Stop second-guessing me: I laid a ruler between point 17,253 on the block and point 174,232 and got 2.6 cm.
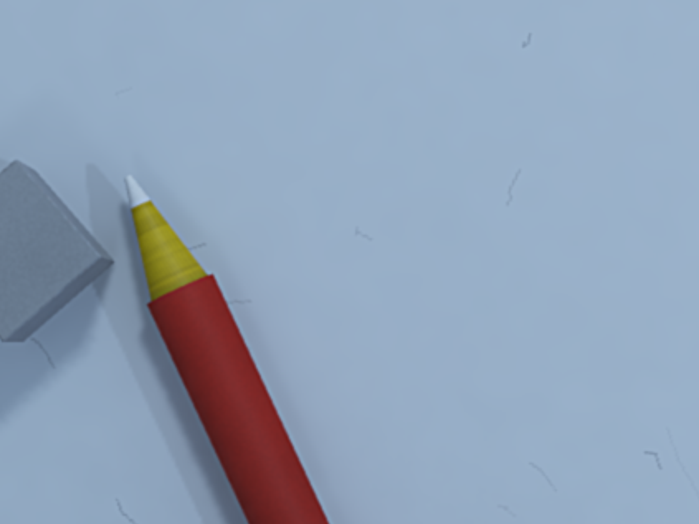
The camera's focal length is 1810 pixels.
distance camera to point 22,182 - 26.9 cm
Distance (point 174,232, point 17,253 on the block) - 2.6 cm
